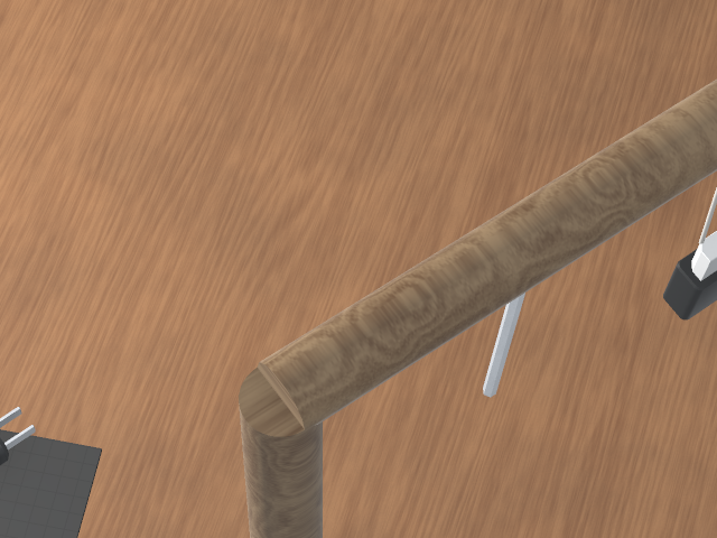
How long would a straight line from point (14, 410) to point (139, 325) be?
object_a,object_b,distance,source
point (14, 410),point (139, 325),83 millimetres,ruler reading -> 83 millimetres.
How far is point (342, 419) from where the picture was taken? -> About 1045 millimetres.
